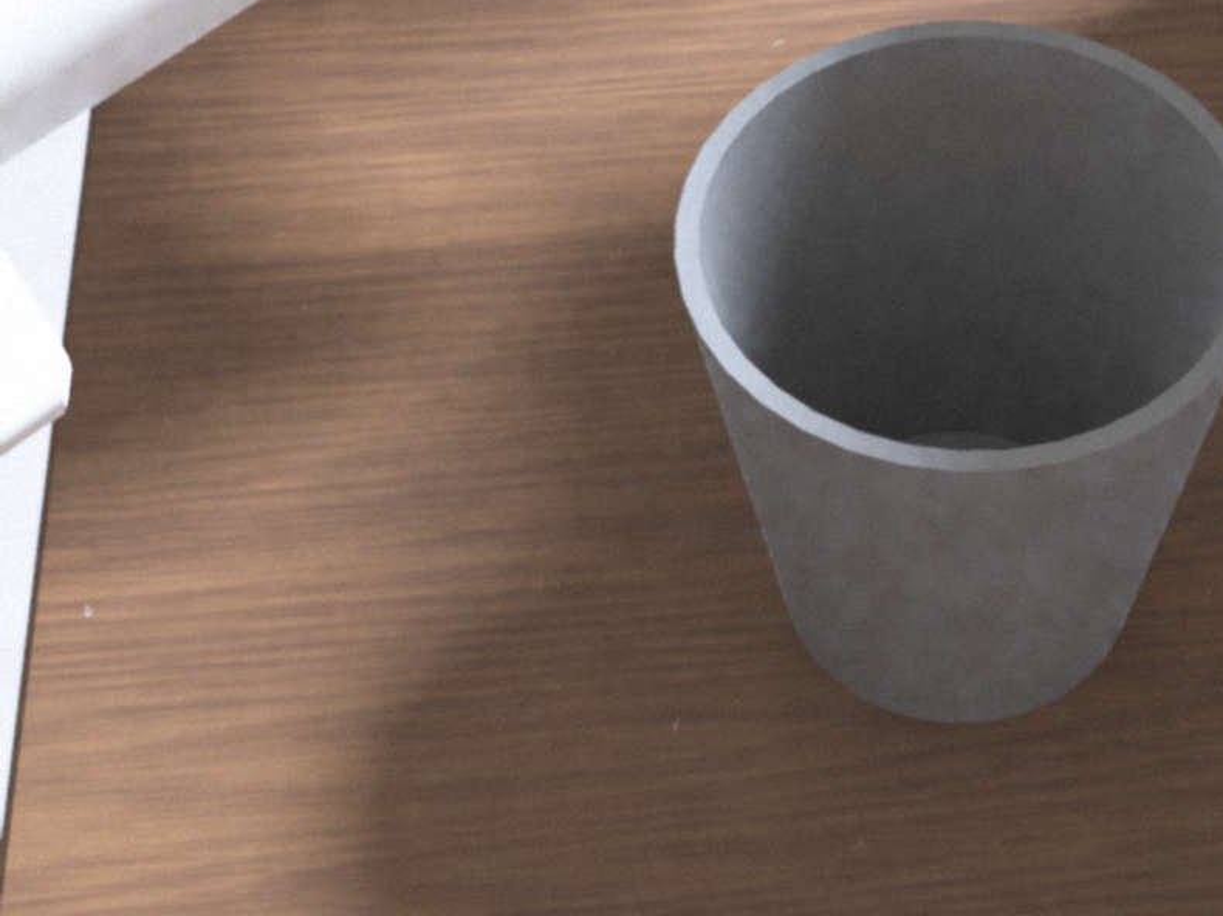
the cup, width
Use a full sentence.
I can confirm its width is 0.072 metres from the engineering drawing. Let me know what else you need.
The span of the cup from edge to edge is 0.072 metres.
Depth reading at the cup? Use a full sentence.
The range from the camera to the cup is 0.388 metres.
